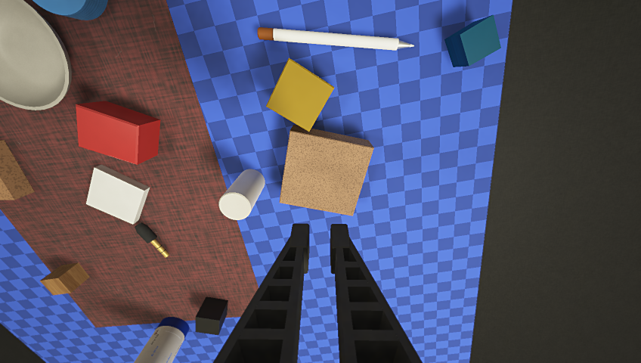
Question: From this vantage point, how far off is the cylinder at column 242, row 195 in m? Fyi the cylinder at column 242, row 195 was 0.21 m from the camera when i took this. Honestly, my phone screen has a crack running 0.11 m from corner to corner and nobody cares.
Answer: 0.21 m

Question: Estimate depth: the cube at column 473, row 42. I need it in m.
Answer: about 0.19 m

